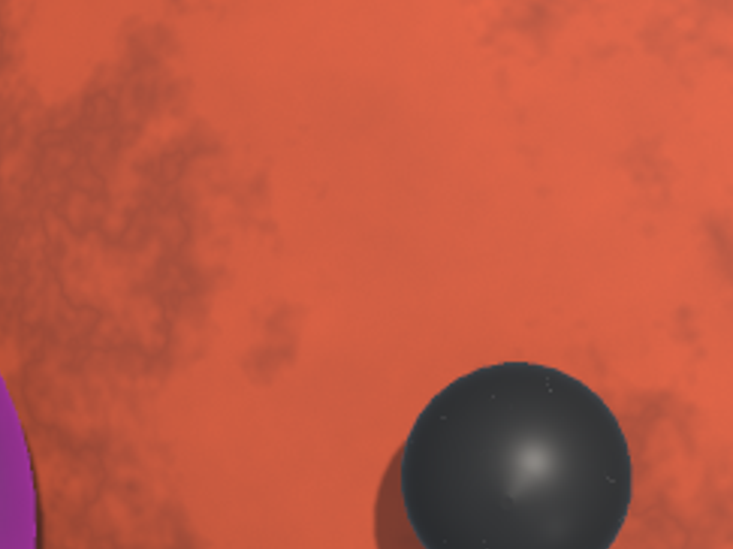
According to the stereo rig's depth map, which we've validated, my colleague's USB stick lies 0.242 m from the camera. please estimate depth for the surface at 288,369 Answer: It's 0.308 m away.
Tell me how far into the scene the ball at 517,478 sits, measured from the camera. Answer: It's 0.223 m away.
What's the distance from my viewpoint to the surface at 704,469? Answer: 0.273 m from the camera.
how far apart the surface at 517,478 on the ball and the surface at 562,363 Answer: approx 0.071 m
